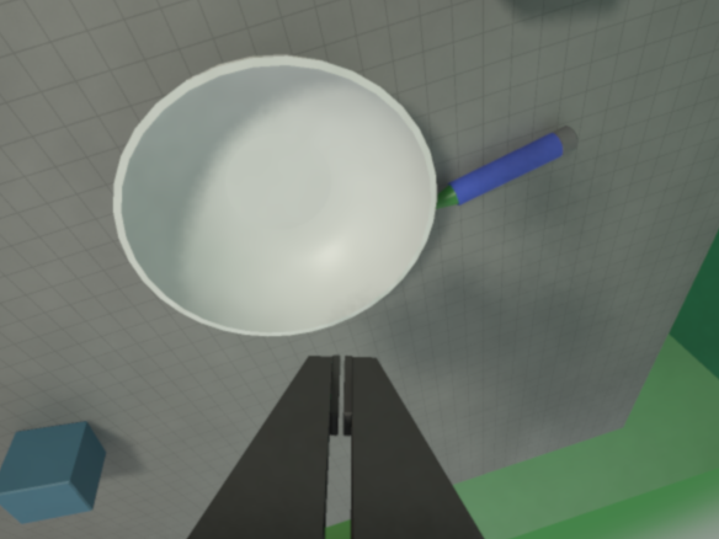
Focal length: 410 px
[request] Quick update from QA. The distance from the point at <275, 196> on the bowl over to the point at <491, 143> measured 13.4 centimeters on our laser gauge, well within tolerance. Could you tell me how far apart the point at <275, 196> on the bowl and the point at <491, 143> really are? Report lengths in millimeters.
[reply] 134 millimetres
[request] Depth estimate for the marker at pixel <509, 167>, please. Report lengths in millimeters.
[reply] 249 millimetres
